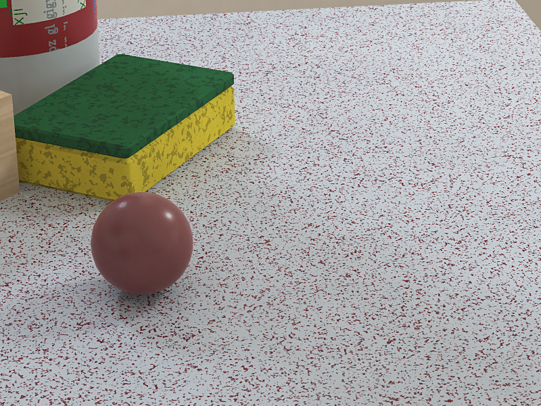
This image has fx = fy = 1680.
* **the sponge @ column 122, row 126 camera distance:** 741mm
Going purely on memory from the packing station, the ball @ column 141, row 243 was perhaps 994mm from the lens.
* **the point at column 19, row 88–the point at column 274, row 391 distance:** 267mm
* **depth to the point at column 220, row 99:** 792mm
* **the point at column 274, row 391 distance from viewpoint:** 591mm
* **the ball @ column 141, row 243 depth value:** 634mm
